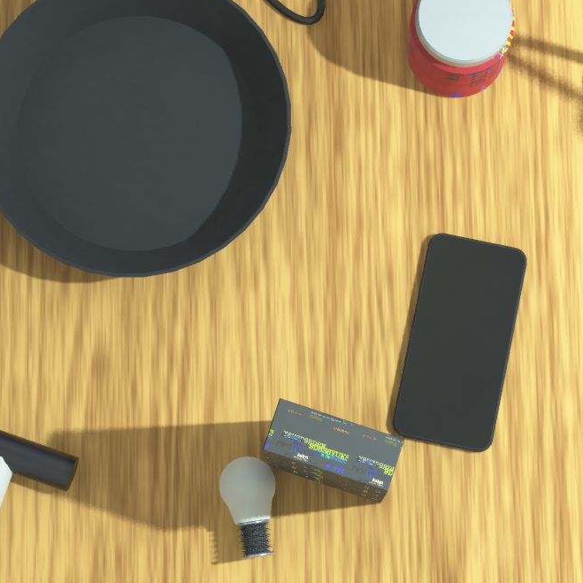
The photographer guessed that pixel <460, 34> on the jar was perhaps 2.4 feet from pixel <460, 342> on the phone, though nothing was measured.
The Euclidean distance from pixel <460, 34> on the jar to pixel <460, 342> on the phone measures 0.8 feet.
